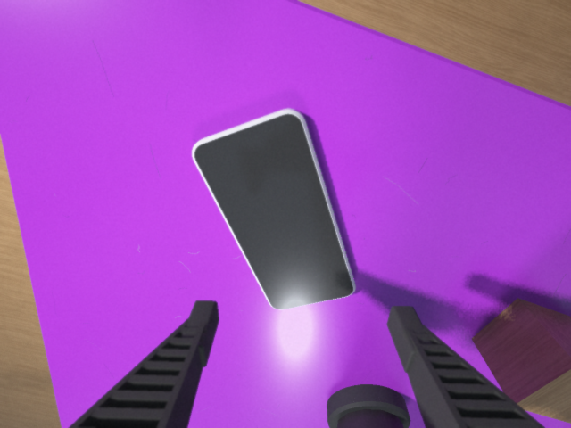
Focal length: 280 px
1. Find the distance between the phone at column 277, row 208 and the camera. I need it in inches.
7.4 inches
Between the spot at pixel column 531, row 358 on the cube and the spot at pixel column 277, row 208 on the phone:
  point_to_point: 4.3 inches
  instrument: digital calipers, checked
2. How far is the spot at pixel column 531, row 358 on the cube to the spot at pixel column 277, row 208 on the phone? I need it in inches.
4.3 inches
